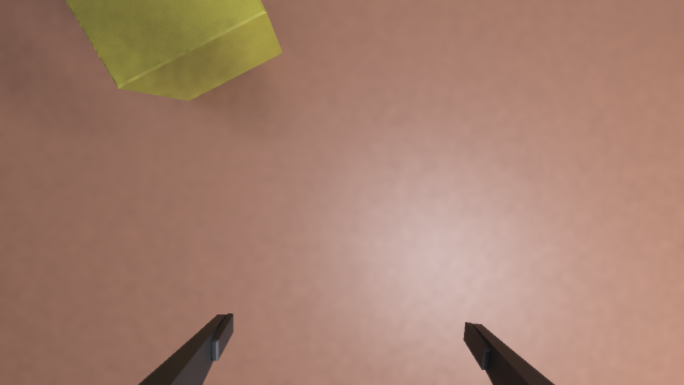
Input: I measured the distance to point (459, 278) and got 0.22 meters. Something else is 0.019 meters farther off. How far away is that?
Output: 0.239 meters.
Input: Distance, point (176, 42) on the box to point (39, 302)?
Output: 0.175 meters.
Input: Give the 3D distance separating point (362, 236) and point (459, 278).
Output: 0.063 meters.
